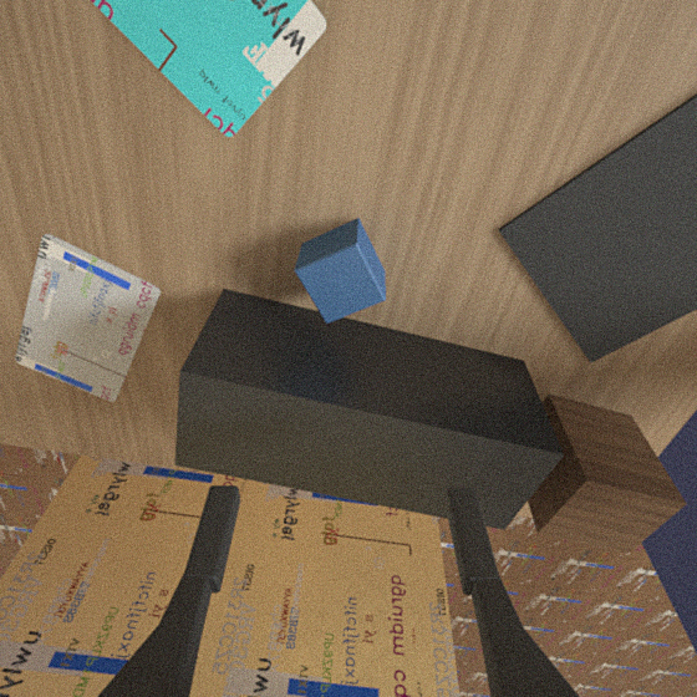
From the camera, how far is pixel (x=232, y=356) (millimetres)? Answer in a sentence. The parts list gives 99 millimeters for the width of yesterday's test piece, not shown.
I'd say 185 millimeters.
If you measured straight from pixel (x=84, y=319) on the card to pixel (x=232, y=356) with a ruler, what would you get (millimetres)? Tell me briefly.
Roughly 100 millimeters.
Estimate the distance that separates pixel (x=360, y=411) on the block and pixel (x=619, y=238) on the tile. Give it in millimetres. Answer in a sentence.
The distance is about 129 millimeters.
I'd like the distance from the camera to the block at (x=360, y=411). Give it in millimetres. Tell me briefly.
About 179 millimeters.
